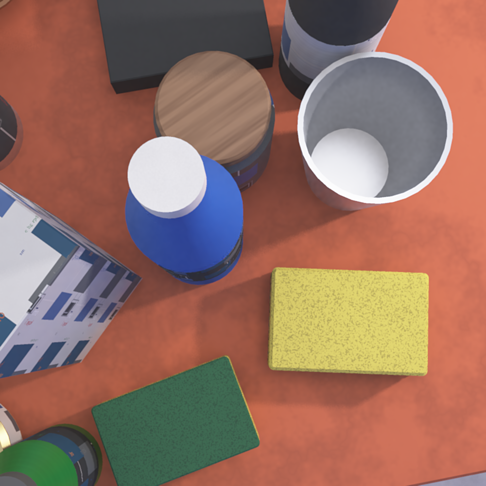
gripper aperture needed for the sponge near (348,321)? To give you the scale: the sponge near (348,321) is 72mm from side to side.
72mm
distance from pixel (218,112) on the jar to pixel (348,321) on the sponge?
176mm
